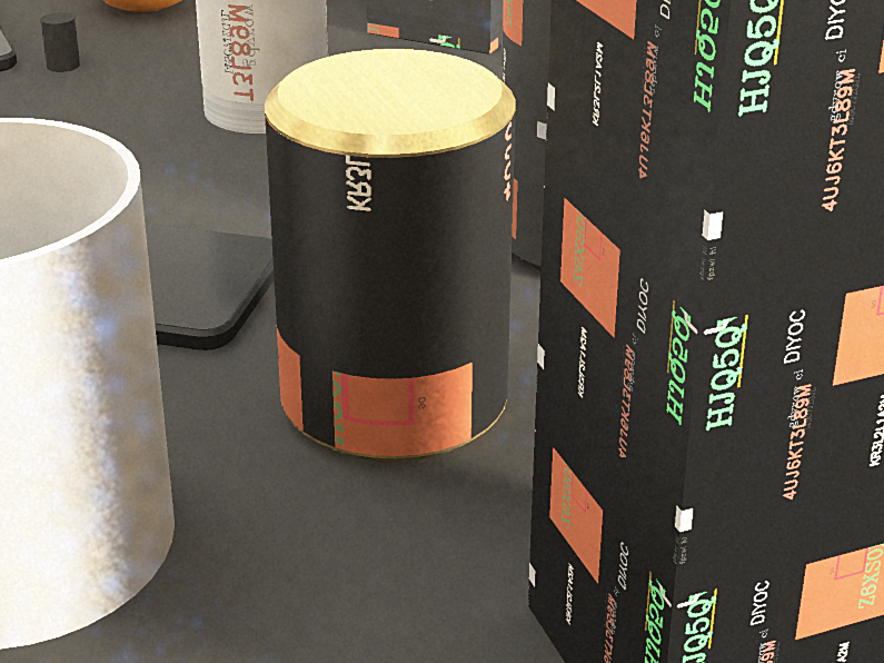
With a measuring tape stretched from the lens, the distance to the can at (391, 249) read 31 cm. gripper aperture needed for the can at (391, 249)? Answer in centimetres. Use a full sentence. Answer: The can at (391, 249) has a width of 5.2 cm.
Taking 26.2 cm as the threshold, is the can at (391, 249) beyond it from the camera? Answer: Yes
